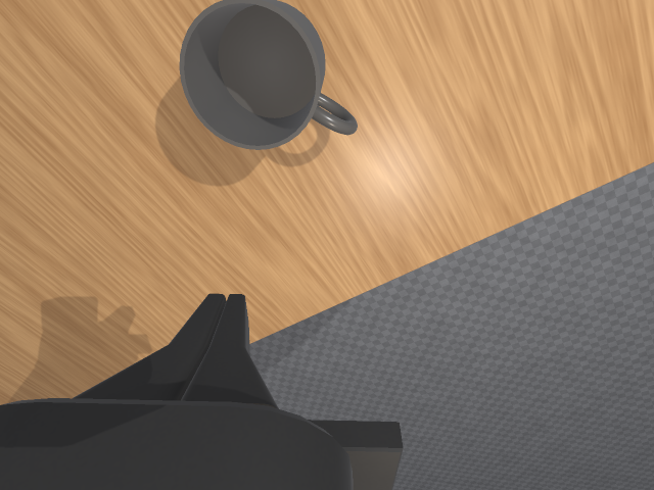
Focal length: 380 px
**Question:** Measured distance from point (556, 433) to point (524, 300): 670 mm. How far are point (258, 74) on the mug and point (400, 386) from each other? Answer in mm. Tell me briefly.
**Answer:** I get 1181 mm.

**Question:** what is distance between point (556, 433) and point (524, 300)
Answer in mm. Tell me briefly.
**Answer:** 670 mm, going by the figure you gave.

